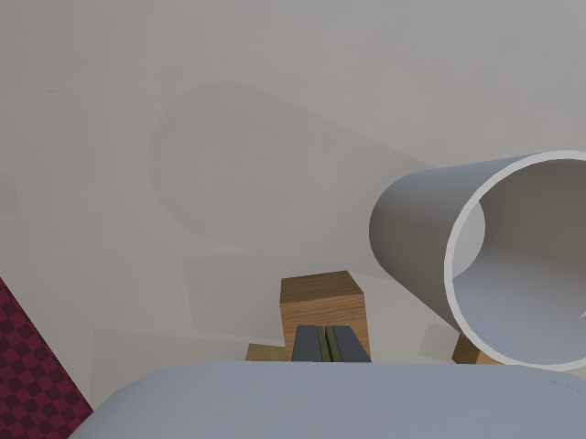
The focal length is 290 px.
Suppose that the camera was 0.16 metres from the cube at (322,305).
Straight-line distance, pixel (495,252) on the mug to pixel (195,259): 0.2 metres.
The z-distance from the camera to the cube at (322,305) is 0.16 metres.
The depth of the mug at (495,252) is 0.19 metres.
